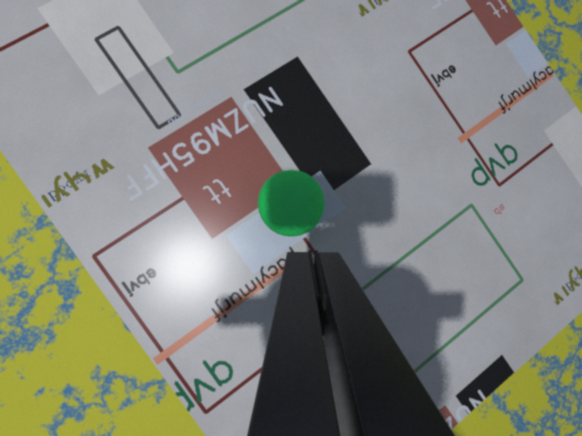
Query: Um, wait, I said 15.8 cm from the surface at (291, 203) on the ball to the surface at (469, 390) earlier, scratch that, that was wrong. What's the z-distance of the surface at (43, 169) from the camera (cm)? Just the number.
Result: 19.6
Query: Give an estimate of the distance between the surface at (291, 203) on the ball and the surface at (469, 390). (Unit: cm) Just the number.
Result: 18.3
